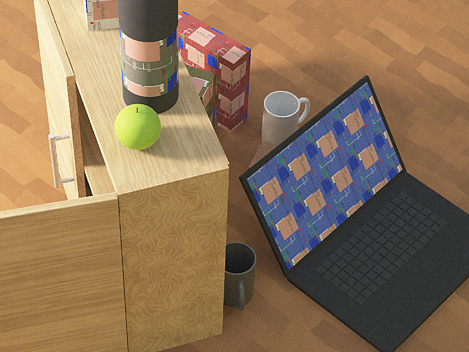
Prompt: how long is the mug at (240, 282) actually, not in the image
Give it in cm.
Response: ~12 cm

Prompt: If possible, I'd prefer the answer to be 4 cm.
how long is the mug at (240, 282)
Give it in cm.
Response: ~12 cm

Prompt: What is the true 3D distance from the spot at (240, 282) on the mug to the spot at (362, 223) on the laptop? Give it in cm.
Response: ~32 cm

